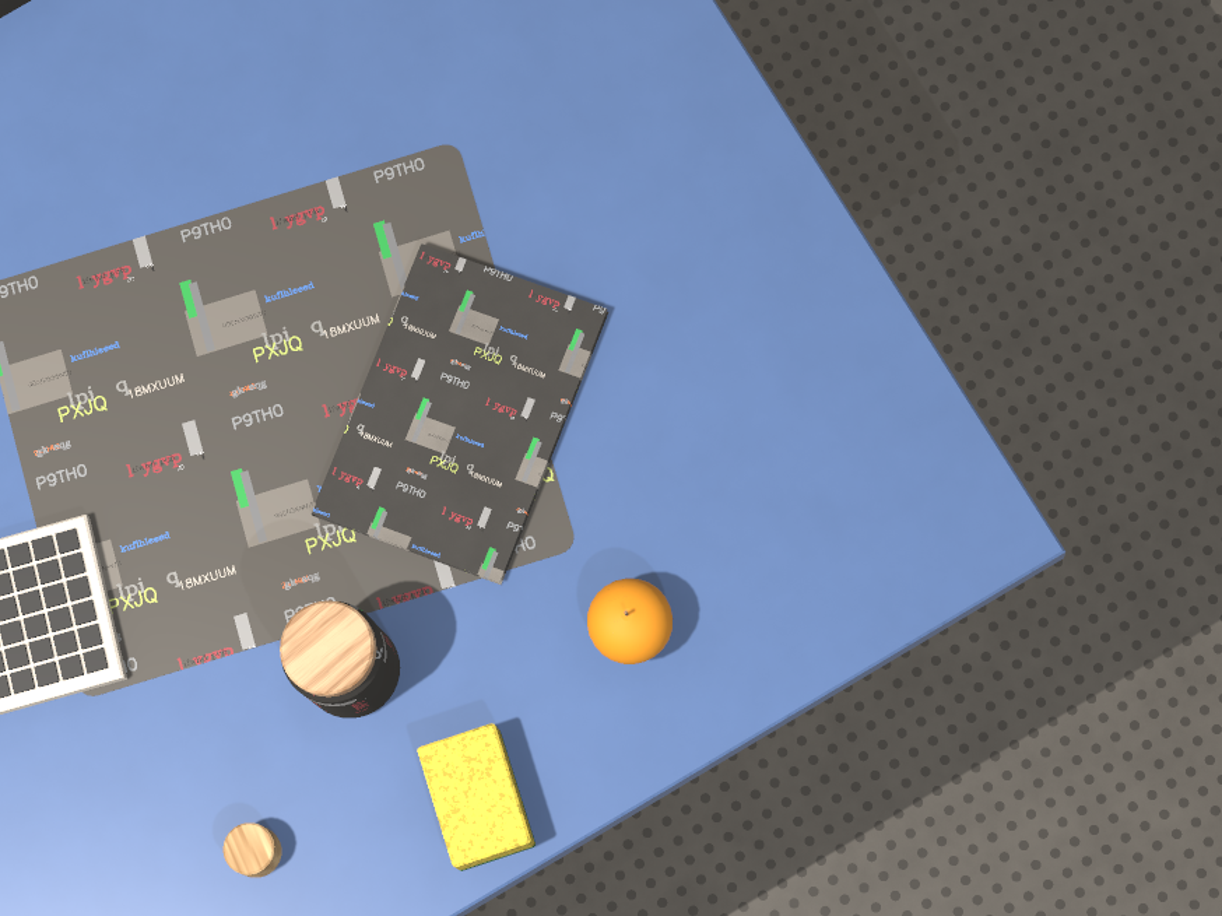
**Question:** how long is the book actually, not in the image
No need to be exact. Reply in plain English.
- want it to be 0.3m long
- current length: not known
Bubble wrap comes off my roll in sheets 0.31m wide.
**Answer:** Roughly 0.2m at its longest.

